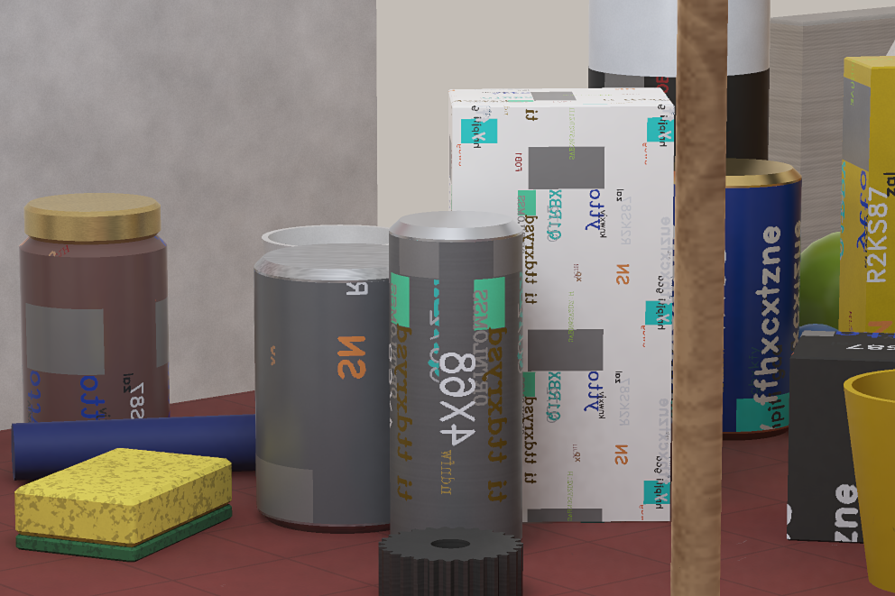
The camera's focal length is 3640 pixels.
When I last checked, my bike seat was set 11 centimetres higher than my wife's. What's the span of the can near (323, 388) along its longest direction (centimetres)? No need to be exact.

12 centimetres

